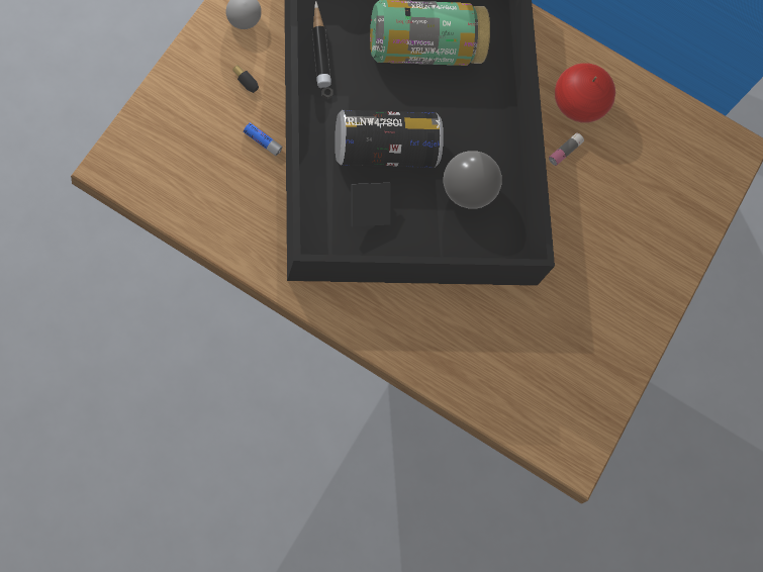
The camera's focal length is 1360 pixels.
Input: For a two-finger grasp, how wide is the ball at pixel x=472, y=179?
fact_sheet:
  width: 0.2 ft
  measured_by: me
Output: 0.2 ft
